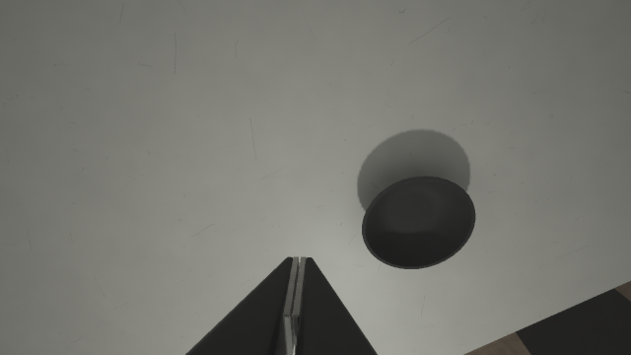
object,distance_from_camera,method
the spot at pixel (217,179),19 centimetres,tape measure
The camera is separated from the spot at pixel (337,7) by 14 centimetres.
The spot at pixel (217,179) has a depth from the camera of 19 centimetres.
